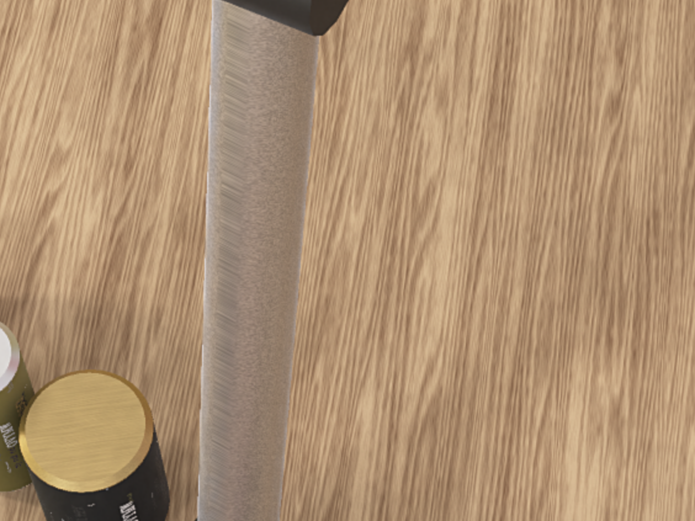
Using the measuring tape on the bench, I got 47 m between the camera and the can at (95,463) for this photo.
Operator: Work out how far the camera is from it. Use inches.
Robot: 47 m can't be right. It looks like about 47.2 inches.
